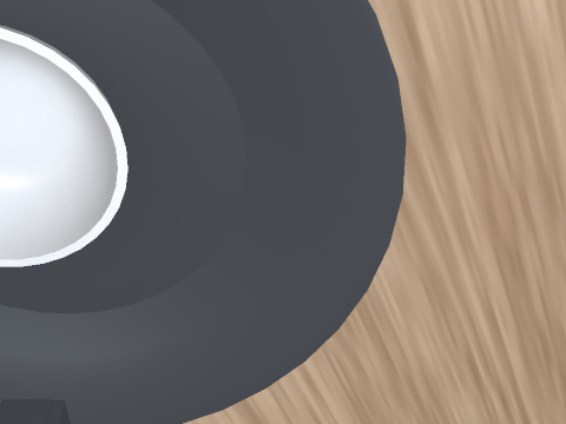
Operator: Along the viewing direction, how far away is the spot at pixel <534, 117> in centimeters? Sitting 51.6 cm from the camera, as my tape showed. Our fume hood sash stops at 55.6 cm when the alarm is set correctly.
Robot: 51.6 cm
